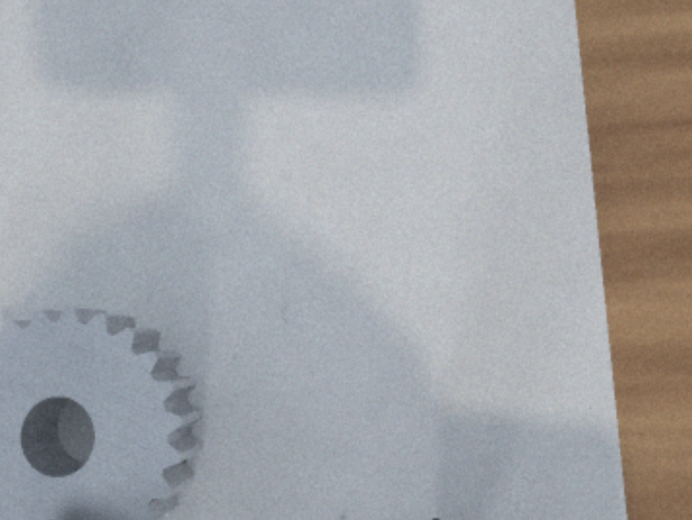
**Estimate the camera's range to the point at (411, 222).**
Close to 14.8 cm.

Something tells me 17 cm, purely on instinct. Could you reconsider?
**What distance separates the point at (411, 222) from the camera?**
The point at (411, 222) sits about 14.8 cm away.

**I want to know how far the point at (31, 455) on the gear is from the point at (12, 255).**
I'd say 4 cm.

